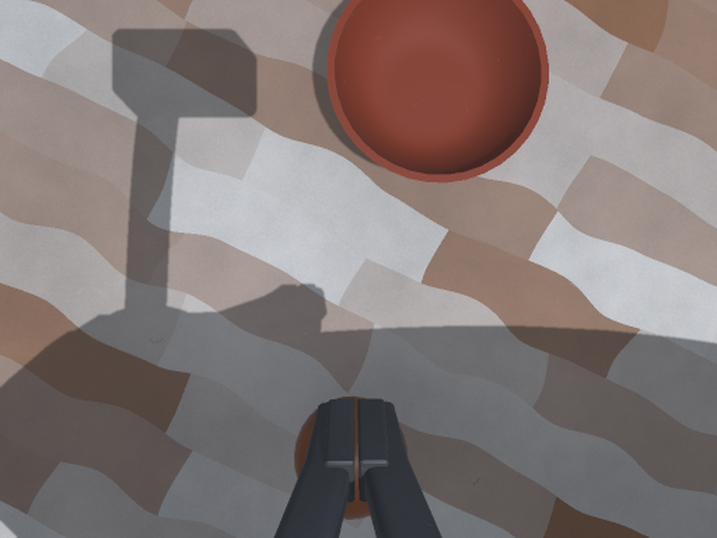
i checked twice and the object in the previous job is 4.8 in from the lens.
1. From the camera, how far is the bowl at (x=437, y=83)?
7.5 in
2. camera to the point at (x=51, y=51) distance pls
7.4 in
